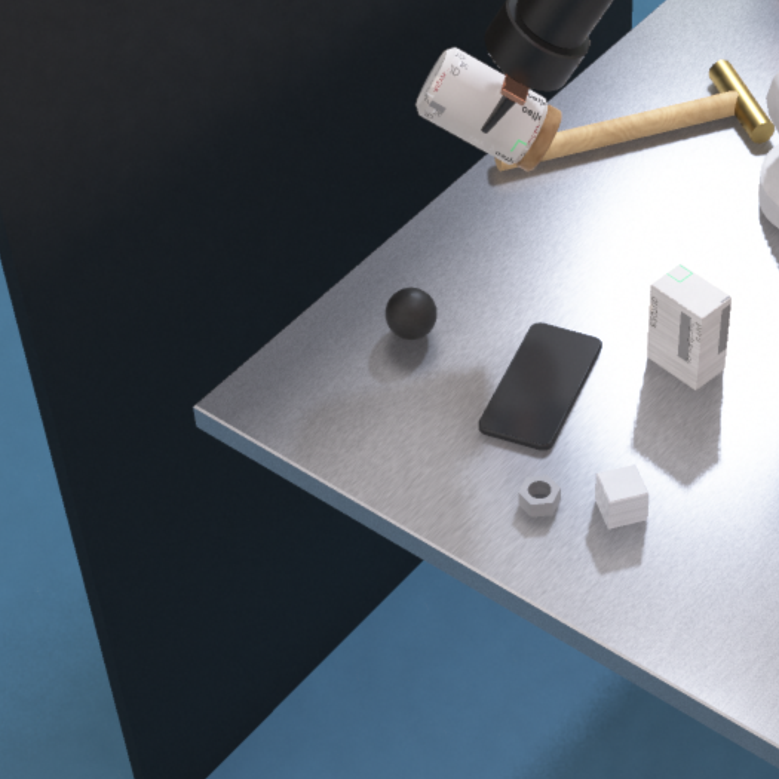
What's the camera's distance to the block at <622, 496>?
1.78m.
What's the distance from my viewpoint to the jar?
1.85m.
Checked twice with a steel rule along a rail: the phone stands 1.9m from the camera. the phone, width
0.07m.
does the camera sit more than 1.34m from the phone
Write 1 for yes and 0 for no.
1
